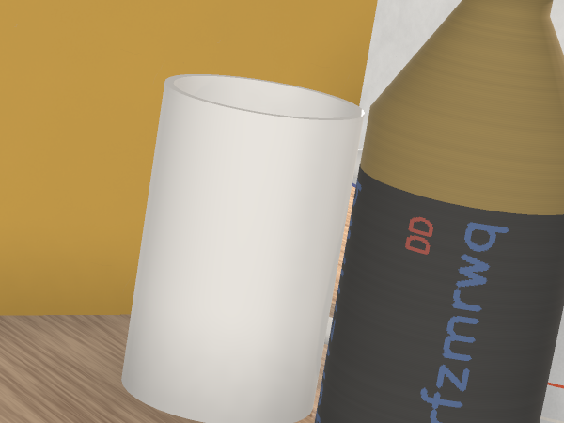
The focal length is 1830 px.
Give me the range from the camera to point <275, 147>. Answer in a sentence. In camera coordinates, point <275, 147> has a depth of 23.5 inches.
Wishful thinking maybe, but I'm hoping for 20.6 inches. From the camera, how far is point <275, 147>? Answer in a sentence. The depth of point <275, 147> is 23.5 inches.
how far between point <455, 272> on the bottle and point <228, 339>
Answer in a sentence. The direct distance between point <455, 272> on the bottle and point <228, 339> works out to 4.6 inches.
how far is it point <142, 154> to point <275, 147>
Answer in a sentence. The vector from point <142, 154> to point <275, 147> has a length of 4.8 inches.
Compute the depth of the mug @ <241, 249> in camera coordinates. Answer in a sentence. The camera sees the mug @ <241, 249> at a depth of 23.8 inches.
